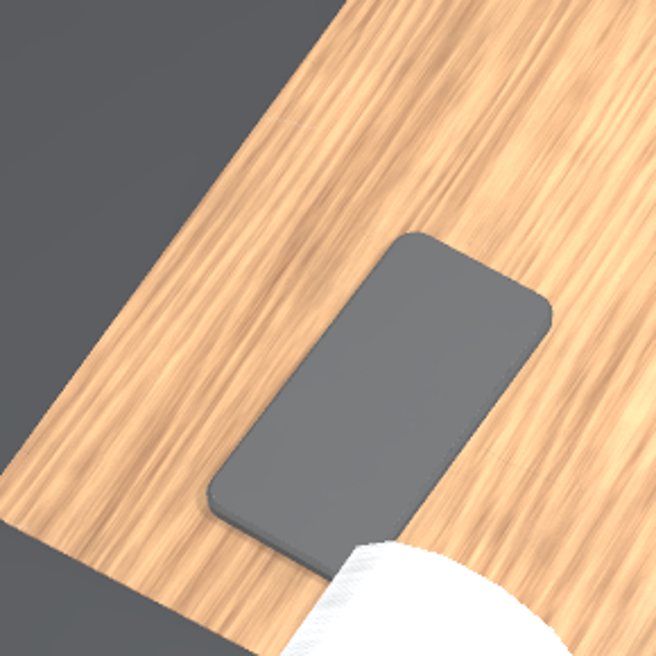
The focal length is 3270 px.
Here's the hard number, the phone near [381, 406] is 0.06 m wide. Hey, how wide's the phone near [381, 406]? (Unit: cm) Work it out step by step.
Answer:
Actual span = 6.0 cm (your figure)
There's nothing to calculate: the width is 6.0 cm.
